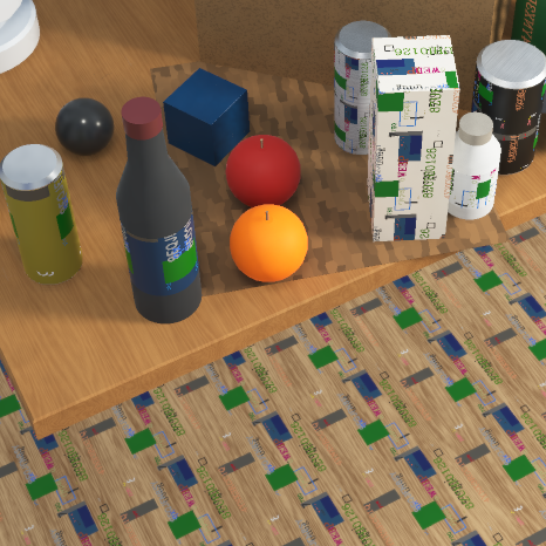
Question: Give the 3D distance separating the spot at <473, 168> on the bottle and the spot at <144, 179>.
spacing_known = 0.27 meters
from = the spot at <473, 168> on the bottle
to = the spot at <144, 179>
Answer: 0.27 meters.

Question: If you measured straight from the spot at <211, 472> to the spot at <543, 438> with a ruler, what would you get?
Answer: 0.47 meters.

